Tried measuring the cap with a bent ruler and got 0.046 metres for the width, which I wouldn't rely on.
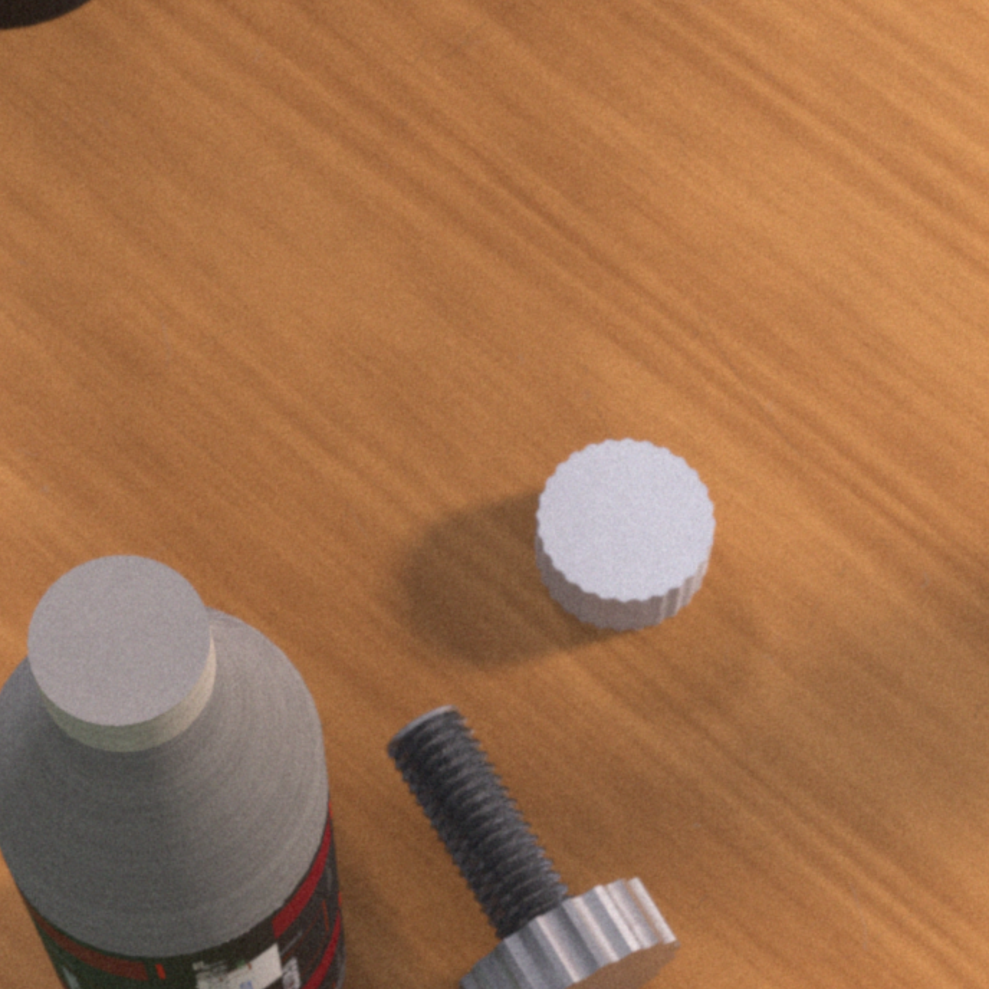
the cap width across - 0.041 metres
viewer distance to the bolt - 0.633 metres
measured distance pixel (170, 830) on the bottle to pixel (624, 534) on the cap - 0.204 metres
